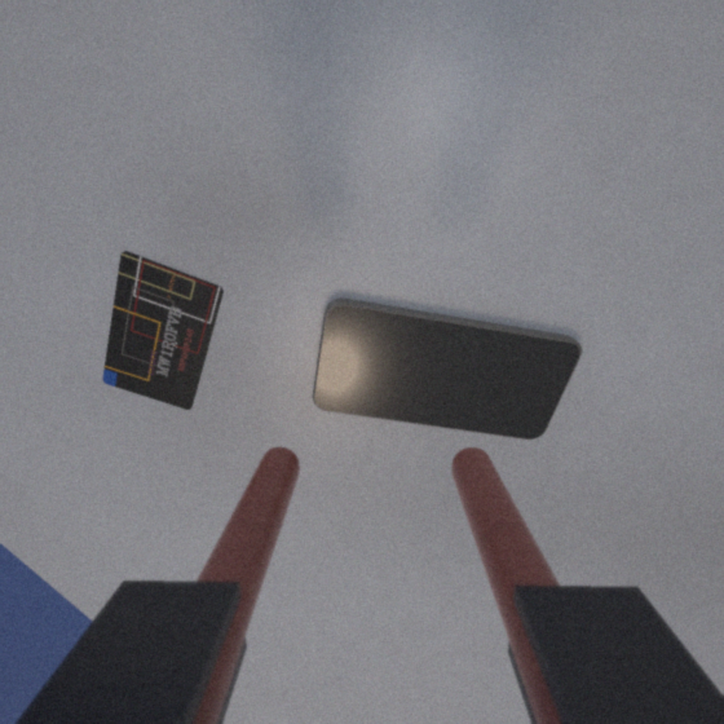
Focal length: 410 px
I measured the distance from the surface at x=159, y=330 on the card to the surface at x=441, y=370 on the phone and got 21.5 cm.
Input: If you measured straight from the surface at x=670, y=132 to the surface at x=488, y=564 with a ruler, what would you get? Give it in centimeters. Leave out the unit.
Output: 28.3
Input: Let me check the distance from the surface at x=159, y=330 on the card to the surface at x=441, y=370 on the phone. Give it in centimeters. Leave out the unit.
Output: 21.5
